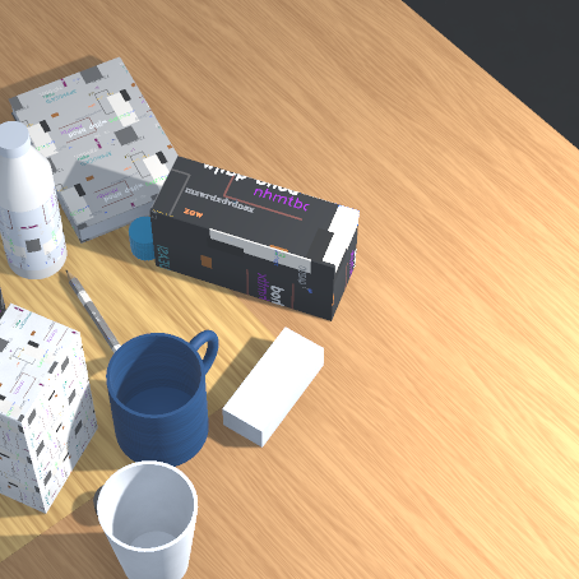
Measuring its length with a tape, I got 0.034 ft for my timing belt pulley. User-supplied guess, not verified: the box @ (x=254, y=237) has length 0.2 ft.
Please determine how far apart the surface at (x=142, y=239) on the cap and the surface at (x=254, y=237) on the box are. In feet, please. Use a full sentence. Measured in 3D, the distance from the surface at (x=142, y=239) on the cap to the surface at (x=254, y=237) on the box is 0.4 ft.
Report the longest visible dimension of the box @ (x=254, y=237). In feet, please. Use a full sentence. The span of the box @ (x=254, y=237) along its longest direction is 0.6 ft.
